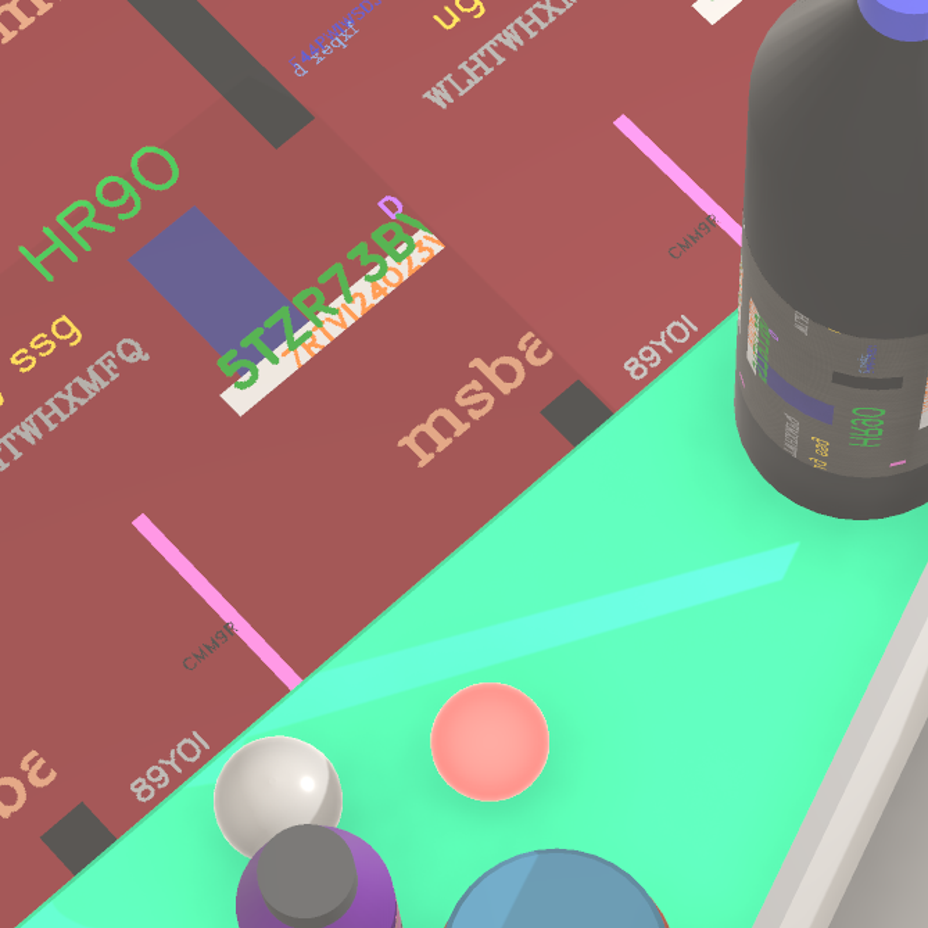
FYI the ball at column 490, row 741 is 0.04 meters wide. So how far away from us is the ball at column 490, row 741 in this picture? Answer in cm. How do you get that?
Actual size ≈ 4.0 cm (given)
Endpoints: (437, 715), (542, 768)
Size in pixels = √((542 - 437)² + (768 - 715)²) = 118 px
Focal length ≈ 3890 px
Distance = focal length · actual size / size in pixels = 3890 · 4.0 / 118 = 131.9 cm
